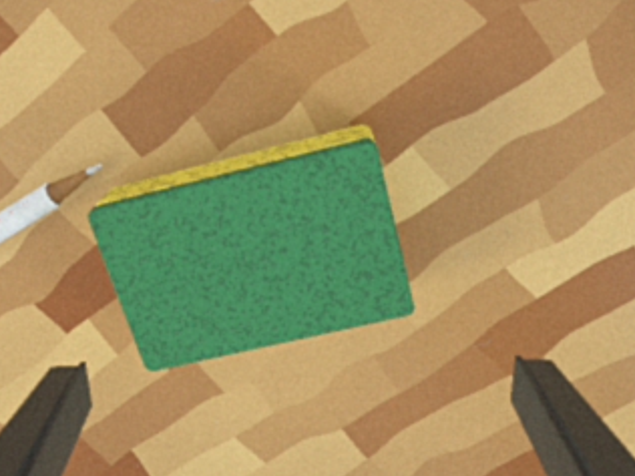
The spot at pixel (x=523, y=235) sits 255 mm from the camera.
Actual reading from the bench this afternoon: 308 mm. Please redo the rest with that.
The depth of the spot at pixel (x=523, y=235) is 308 mm.
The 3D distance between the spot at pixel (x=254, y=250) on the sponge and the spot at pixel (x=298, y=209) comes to 25 mm.
